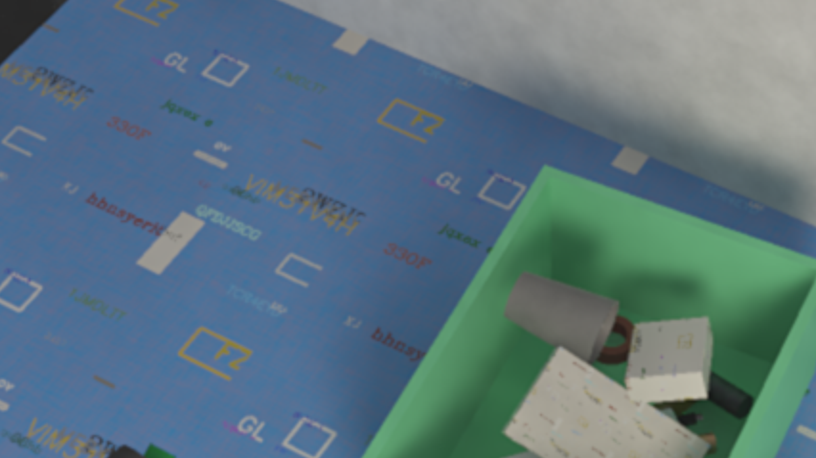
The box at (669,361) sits 5.2 ft from the camera.
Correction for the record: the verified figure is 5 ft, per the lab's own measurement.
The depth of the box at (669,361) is 5 ft.
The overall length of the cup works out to 0.3 ft.
